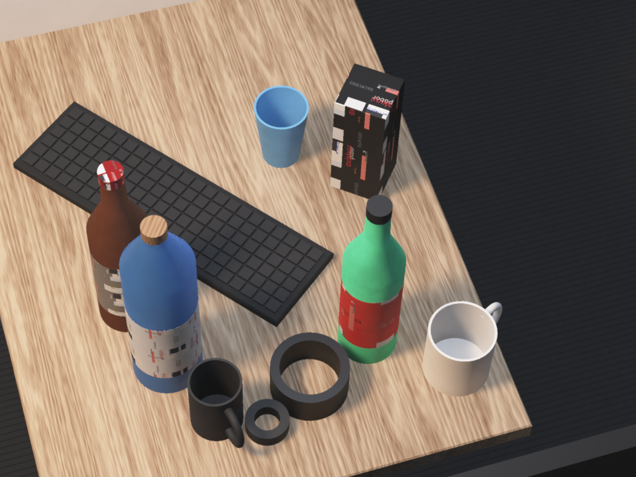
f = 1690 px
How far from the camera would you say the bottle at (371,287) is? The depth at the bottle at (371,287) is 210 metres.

It looks closer to 1.99 metres, so I'd double-check that 210 metres.

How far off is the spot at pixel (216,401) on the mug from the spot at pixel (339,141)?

approx. 0.38 metres

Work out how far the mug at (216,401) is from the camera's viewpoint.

approx. 2.1 metres

